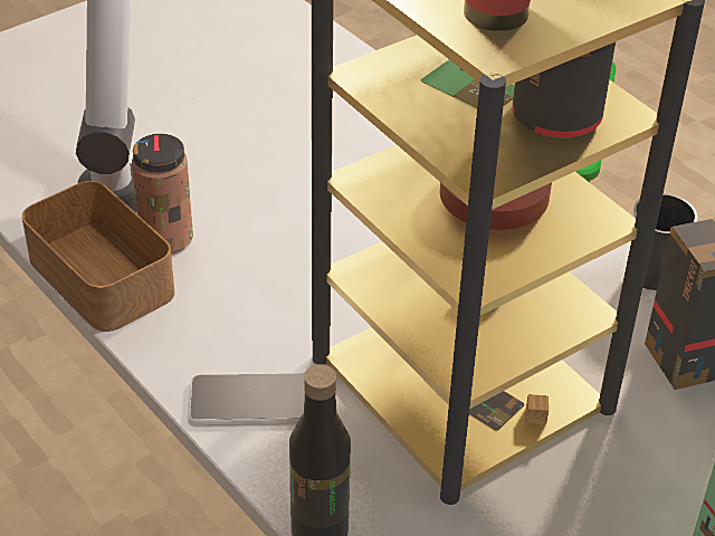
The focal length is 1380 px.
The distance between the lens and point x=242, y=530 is 2.6 m.
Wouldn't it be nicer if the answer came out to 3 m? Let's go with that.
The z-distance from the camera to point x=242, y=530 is 2.6 m.
